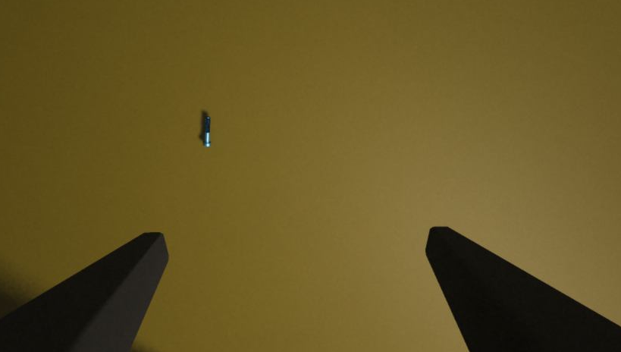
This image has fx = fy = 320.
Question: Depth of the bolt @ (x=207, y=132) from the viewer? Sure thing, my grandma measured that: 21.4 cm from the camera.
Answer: The camera is 21.4 cm from the bolt @ (x=207, y=132).

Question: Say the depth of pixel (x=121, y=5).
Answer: 18.2 cm.

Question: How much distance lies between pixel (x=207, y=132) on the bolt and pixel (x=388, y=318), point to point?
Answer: Straight line: 24.6 cm.

